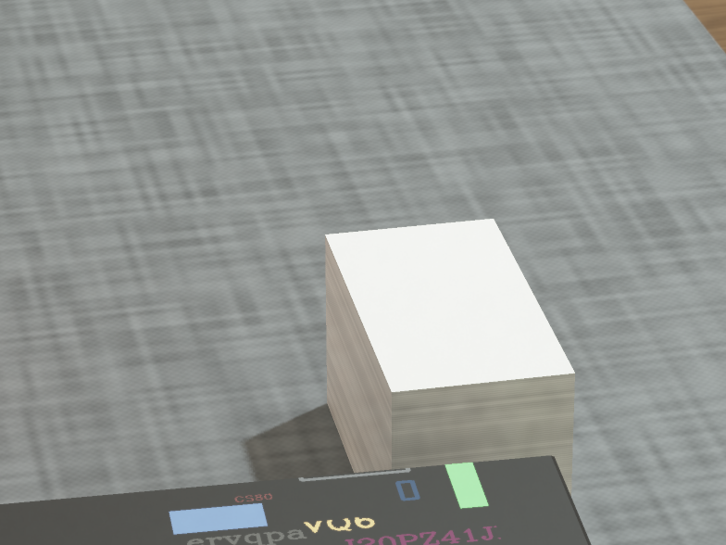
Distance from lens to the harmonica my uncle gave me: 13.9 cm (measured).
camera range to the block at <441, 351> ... 55.8 cm
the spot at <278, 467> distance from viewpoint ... 59.3 cm
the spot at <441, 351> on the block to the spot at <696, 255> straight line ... 12.4 cm
